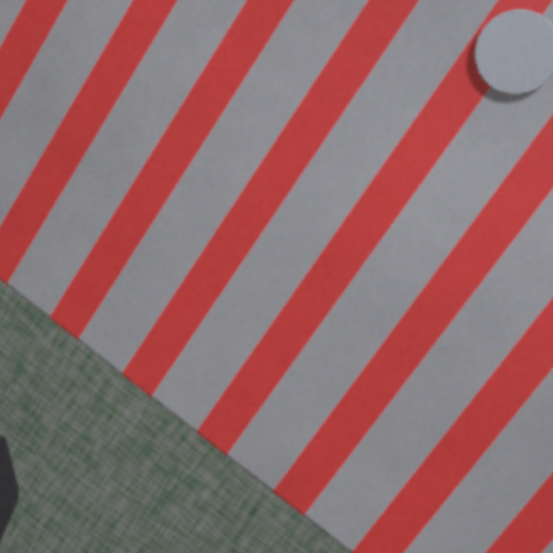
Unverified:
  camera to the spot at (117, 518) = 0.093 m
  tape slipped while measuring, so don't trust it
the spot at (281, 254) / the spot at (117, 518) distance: 1.088 m
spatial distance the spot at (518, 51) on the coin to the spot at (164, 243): 0.113 m
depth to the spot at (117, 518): 1.196 m
